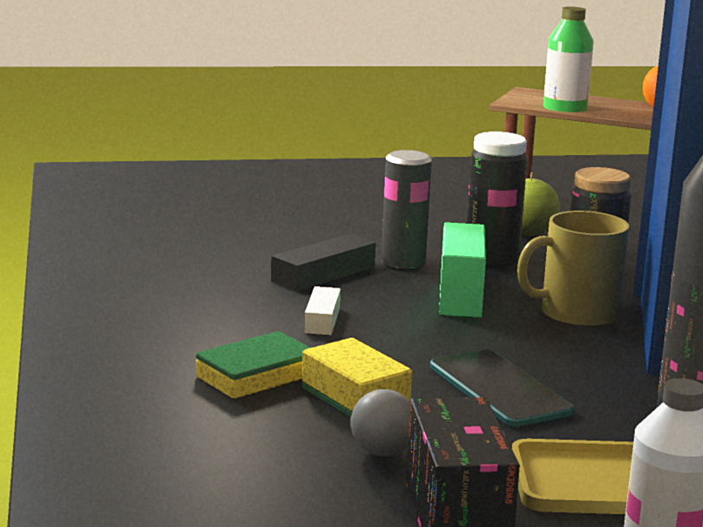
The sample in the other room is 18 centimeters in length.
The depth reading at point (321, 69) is 582.5 centimeters.
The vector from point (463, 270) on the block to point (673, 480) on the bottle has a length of 51.3 centimeters.
